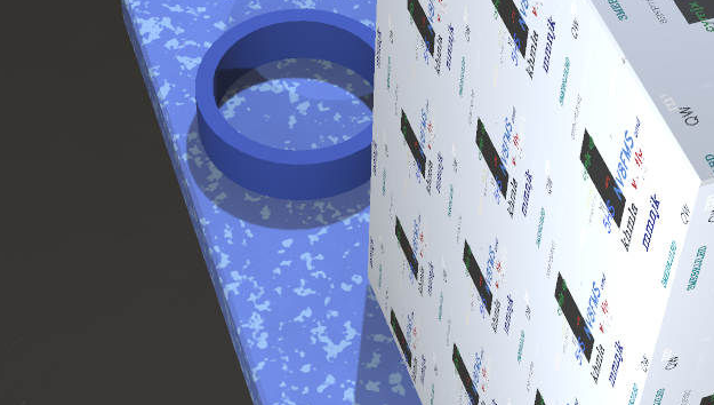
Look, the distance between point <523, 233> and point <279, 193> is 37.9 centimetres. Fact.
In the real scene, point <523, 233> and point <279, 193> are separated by 37.9 centimetres, point to point.
